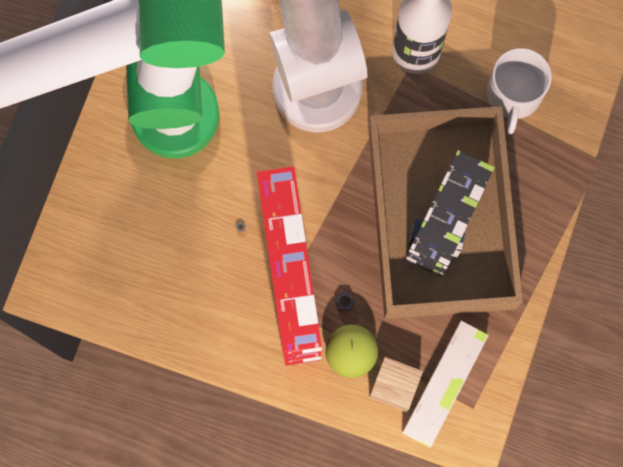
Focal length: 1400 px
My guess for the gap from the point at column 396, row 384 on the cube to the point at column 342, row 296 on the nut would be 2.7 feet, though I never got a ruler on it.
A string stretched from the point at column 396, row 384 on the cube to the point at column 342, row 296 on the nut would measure 0.5 feet.
